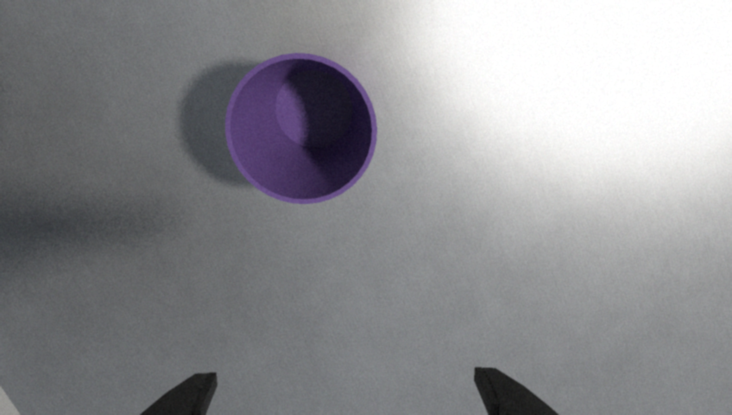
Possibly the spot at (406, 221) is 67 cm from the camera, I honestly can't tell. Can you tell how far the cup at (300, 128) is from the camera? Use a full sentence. The distance between the lens and the cup at (300, 128) is 40.9 cm.
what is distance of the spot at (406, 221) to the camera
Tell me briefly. The camera depth at the spot at (406, 221) is 43.5 cm.
